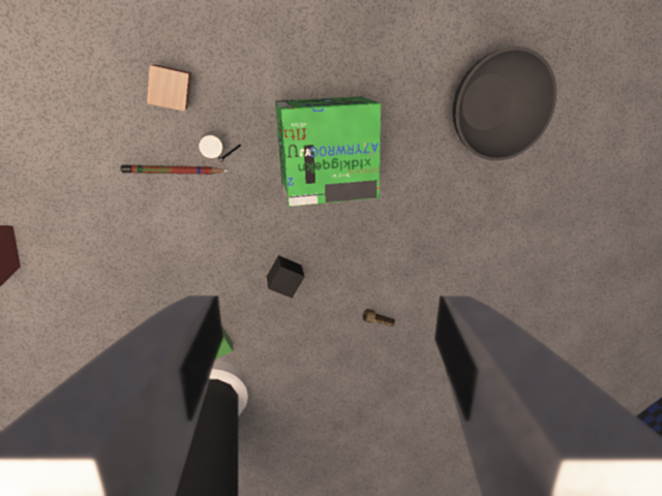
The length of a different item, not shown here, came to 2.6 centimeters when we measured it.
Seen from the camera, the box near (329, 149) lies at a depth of 36.7 centimeters.
